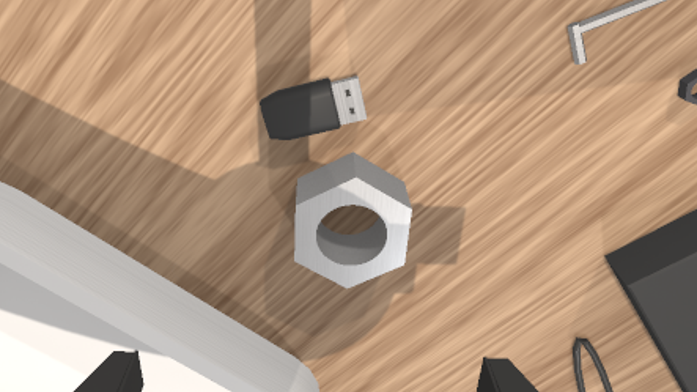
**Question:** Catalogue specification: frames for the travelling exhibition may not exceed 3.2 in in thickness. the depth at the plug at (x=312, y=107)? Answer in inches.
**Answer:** About 7.4 in

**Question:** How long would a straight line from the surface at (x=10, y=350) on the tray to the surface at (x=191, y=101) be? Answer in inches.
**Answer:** About 5.5 in

